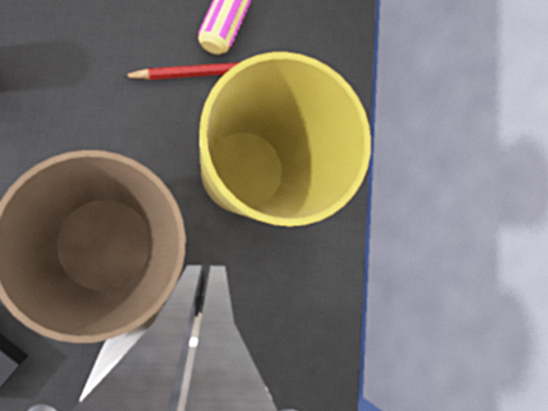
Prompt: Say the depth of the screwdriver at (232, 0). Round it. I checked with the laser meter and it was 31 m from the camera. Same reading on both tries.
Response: Roughly 31 cm. The 31 m figure must have the wrong number or unit.

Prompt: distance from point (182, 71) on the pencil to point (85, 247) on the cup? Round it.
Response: About 13 cm

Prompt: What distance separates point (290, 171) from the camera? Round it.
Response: About 32 cm

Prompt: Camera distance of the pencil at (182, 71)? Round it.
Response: About 32 cm

